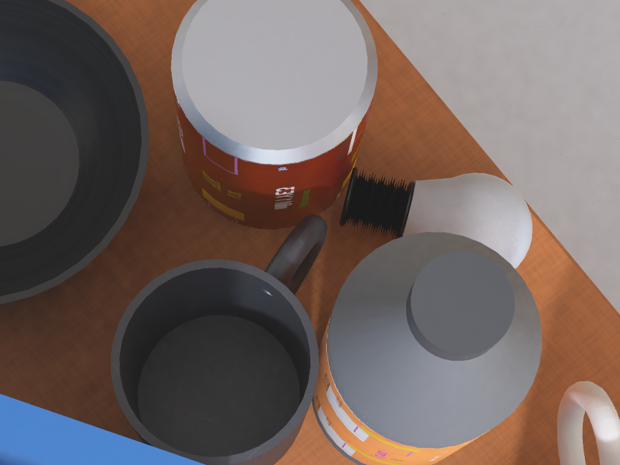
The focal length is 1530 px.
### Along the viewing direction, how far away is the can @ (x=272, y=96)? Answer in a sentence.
I'd say 539 millimeters.

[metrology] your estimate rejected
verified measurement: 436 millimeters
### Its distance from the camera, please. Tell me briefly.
According to the information above, 436 millimeters.

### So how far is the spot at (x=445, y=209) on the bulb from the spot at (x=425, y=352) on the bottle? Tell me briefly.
128 millimeters

